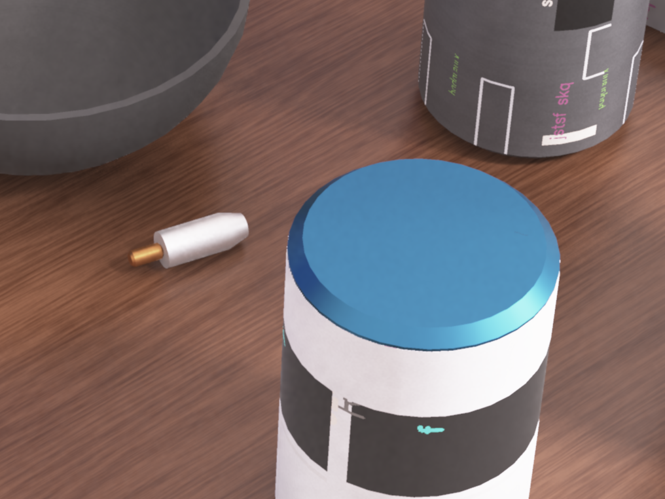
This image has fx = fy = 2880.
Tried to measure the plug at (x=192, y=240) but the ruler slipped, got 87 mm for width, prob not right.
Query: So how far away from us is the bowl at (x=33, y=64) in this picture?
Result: 990 mm
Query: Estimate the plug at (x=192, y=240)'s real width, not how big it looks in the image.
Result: 12 mm
